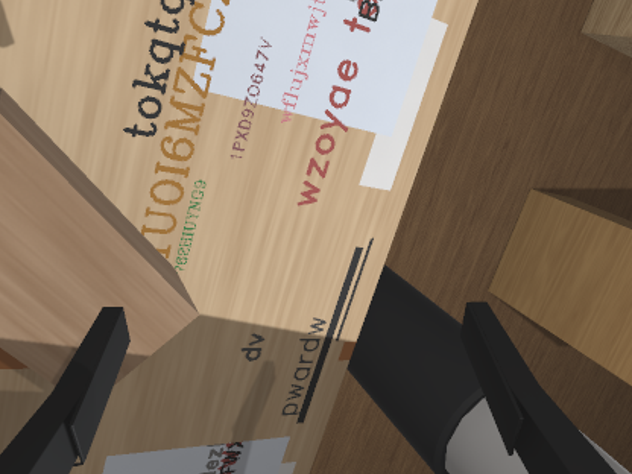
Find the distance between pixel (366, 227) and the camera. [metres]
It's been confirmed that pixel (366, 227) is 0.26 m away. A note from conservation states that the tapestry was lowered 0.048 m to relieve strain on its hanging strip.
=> 0.26
